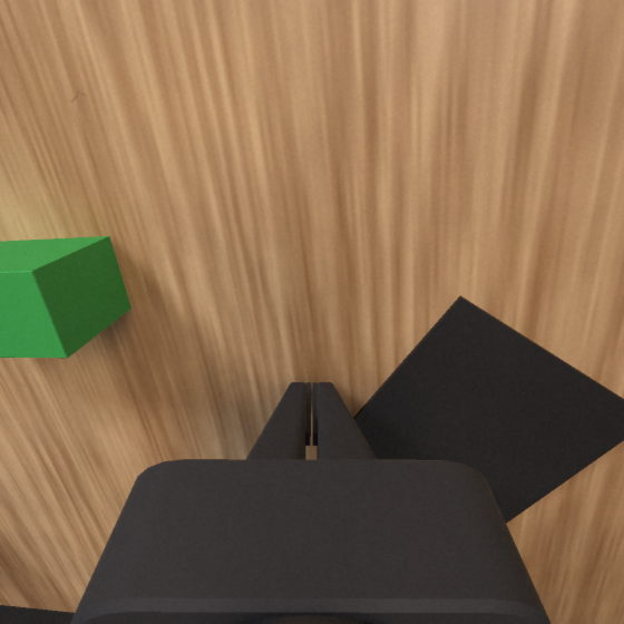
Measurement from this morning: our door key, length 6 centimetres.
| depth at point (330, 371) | 17 centimetres |
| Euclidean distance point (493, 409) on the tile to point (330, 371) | 7 centimetres |
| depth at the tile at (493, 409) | 17 centimetres |
